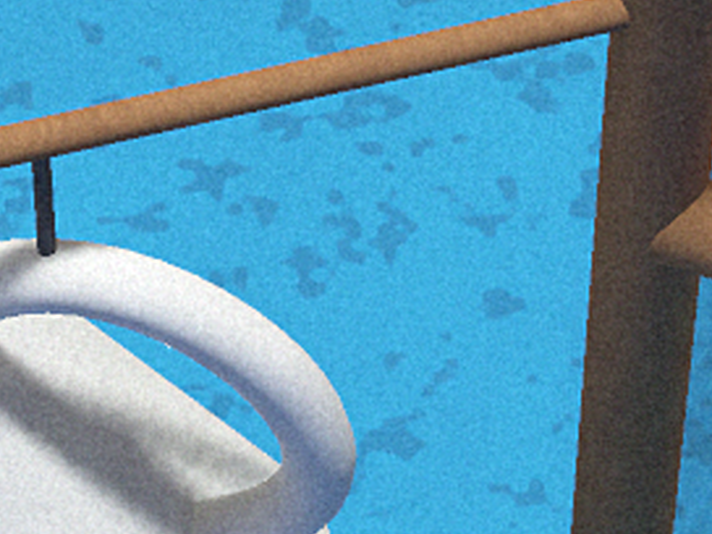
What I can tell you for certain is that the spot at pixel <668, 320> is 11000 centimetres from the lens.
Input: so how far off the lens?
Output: 11000 centimetres can't be right. It looks like about 70.4 centimetres.
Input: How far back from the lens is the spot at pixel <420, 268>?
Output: ~96.6 centimetres
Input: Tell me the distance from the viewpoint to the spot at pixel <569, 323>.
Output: ~95.9 centimetres
